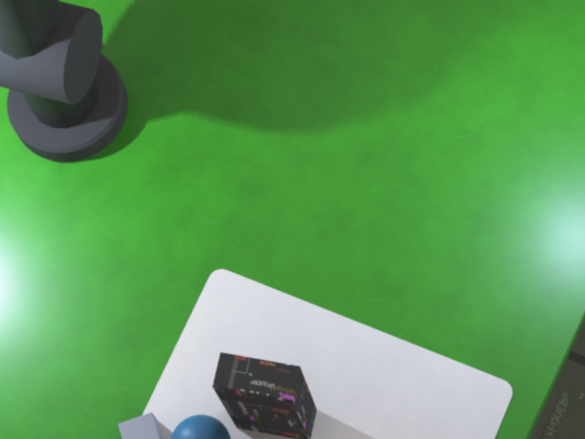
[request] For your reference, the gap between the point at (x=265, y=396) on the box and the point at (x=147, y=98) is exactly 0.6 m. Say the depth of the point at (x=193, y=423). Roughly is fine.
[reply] About 2.2 m
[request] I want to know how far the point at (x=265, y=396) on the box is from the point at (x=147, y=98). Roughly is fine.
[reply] 0.6 m
